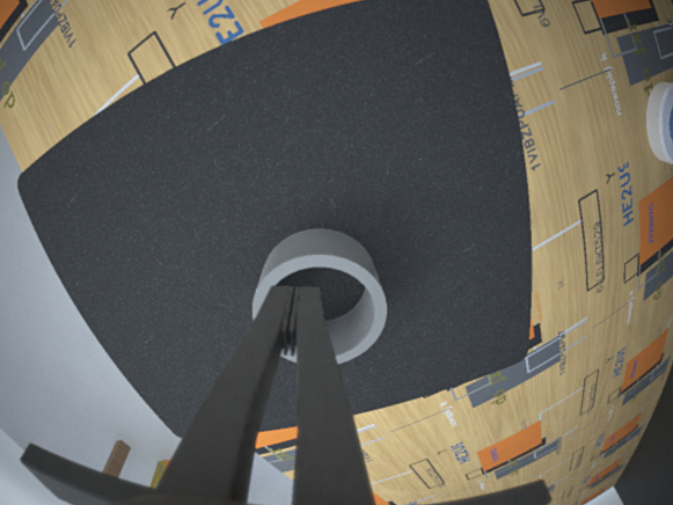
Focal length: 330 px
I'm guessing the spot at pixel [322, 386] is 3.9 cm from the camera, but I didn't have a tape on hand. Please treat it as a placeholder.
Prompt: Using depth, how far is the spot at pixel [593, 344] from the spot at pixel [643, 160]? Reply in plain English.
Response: About 23.6 cm, straight-line.

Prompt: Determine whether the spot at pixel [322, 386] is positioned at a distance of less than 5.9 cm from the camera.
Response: No.

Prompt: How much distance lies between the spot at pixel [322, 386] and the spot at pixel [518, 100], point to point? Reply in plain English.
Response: Estimated: 25 cm.

